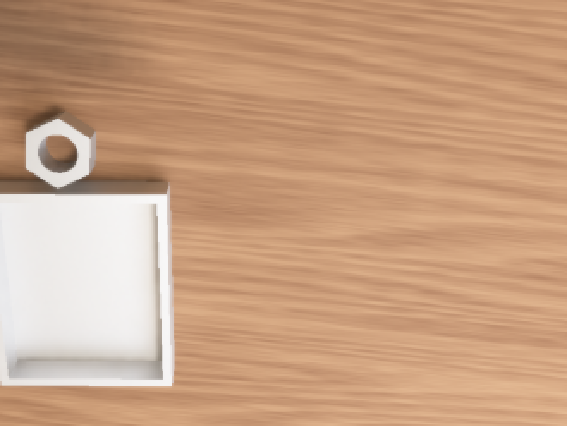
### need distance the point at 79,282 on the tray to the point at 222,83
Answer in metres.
0.138

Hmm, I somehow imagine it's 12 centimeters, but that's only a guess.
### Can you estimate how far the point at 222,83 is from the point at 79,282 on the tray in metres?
0.138

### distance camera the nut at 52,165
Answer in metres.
0.336

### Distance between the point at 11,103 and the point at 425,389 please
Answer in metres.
0.289

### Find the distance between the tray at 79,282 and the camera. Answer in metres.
0.369

